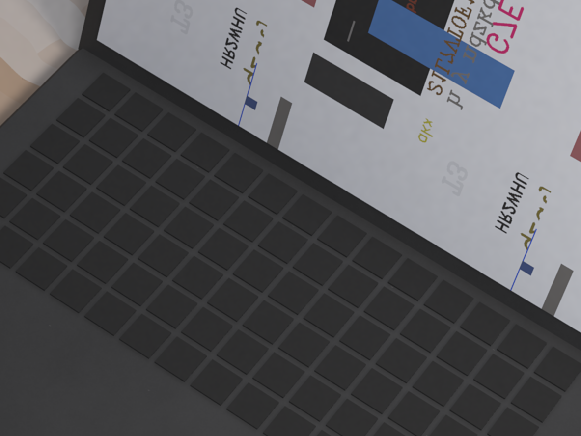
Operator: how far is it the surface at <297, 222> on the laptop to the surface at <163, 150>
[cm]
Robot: 7.2
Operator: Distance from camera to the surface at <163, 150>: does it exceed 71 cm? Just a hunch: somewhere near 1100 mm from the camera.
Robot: yes
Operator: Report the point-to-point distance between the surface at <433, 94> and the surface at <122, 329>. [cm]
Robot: 16.8
